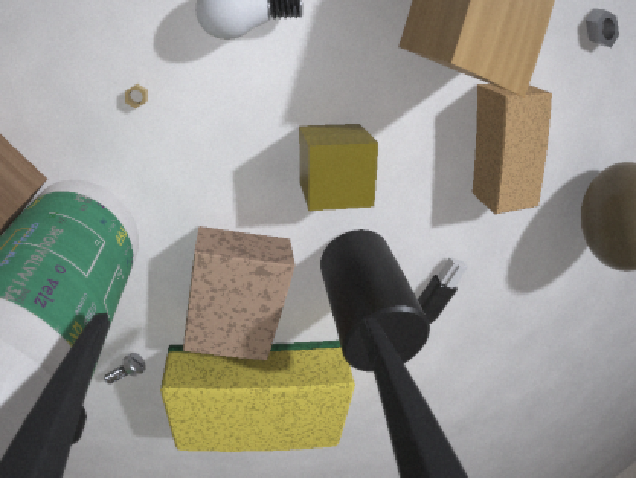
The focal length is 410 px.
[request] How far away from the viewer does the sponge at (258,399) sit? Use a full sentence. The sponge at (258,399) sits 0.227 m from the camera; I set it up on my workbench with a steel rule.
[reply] In camera coordinates, the sponge at (258,399) has a depth of 0.227 m.
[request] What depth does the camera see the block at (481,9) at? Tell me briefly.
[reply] The camera depth at the block at (481,9) is 0.123 m.
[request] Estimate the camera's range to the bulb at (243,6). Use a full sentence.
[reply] The camera sees the bulb at (243,6) at a depth of 0.135 m.
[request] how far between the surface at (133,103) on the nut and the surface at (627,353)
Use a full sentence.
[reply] A straight line from the surface at (133,103) on the nut to the surface at (627,353) would be 0.526 m long.
